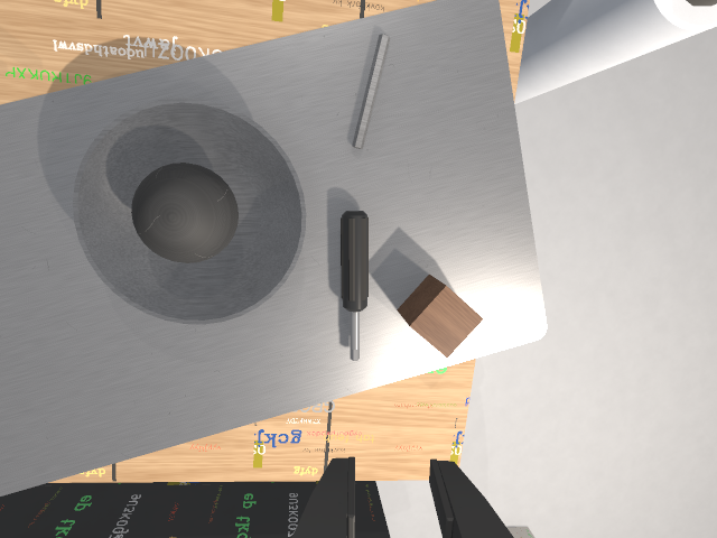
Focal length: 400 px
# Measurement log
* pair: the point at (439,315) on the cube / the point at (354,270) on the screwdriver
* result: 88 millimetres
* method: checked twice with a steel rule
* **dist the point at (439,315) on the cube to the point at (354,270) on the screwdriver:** 88 millimetres
